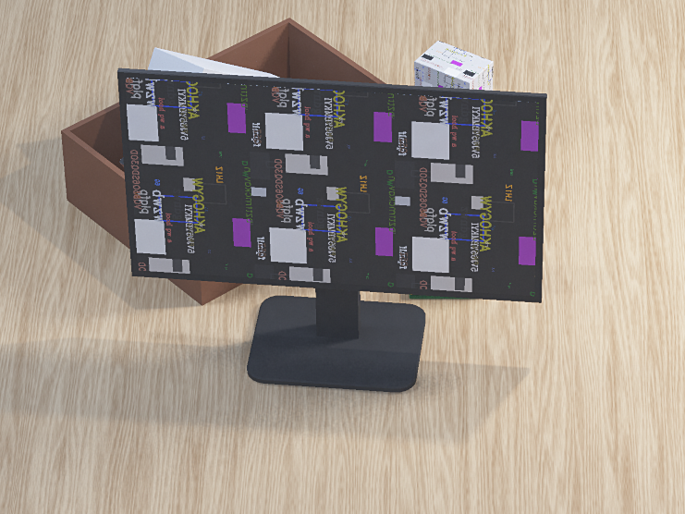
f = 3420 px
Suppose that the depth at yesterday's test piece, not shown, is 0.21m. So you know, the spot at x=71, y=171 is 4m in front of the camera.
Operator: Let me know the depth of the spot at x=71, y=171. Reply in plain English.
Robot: The stated value is 4m.
